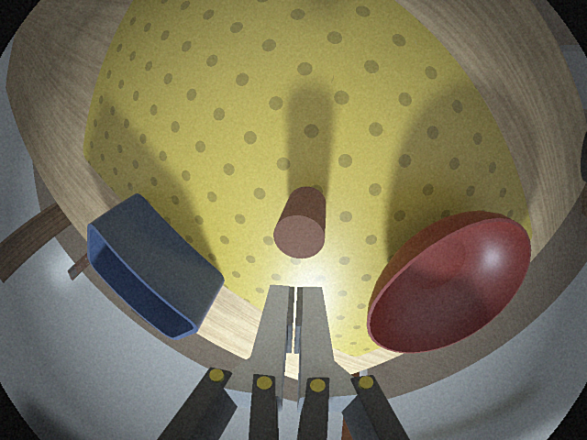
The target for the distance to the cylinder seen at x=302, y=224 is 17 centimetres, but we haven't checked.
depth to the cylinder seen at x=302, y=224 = 13.6 centimetres.
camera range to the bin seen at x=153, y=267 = 18.5 centimetres.
